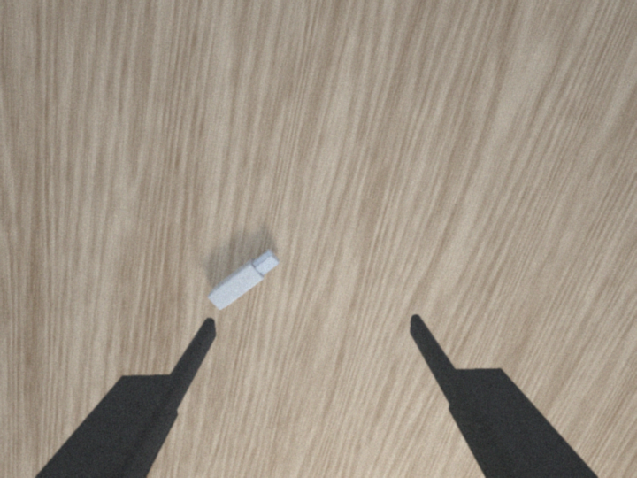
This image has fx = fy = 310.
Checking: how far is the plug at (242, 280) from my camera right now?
22.3 centimeters
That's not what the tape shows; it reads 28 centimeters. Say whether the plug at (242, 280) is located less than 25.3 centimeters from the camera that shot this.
No
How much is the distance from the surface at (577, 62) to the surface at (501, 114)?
7.3 centimeters
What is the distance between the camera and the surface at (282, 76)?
25.5 centimeters
